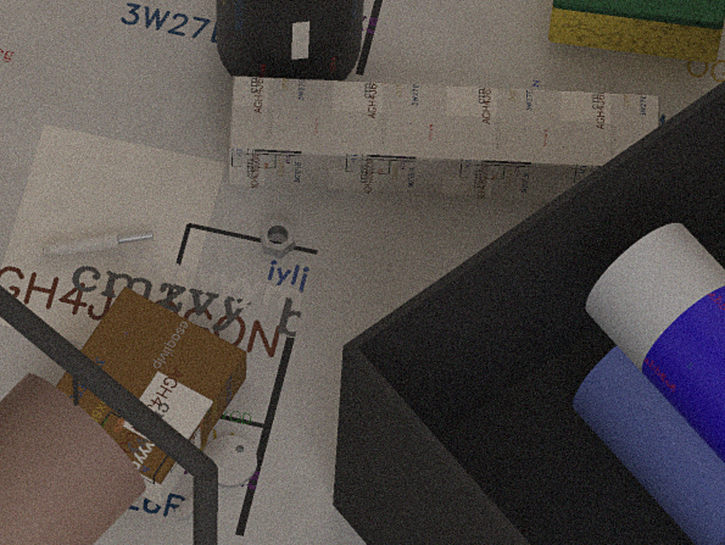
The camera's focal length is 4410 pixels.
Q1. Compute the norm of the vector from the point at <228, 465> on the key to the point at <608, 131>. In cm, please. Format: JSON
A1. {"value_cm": 25}

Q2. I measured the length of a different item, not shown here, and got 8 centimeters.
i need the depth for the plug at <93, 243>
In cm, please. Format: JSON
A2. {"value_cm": 219}

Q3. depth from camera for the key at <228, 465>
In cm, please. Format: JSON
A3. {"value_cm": 214}

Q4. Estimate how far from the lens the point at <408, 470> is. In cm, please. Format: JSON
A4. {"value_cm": 200}

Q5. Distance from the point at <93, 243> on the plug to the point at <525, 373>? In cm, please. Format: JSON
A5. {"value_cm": 22}

